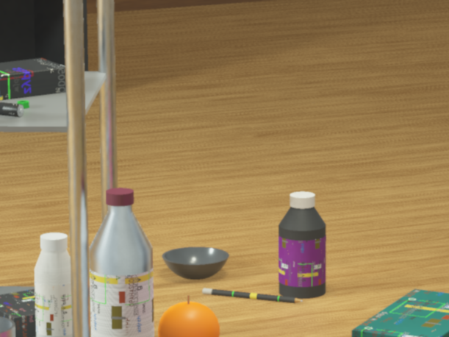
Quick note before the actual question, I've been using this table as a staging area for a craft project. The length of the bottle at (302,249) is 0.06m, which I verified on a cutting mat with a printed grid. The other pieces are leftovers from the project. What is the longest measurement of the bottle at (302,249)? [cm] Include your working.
True span = 6.0 cm (given)
So the length is 6.0 cm.
